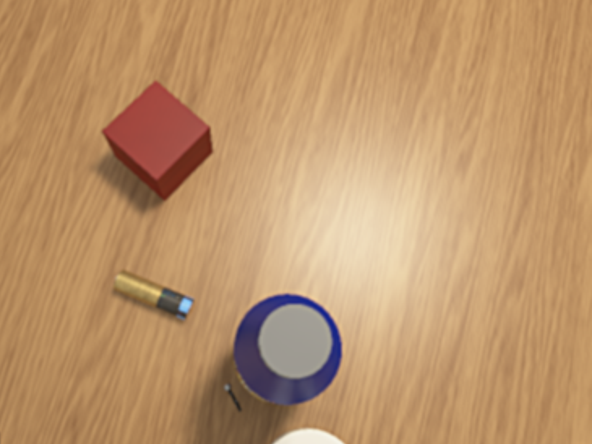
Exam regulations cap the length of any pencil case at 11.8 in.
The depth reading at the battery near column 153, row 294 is 16.7 in.
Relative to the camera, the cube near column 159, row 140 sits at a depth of 16.3 in.
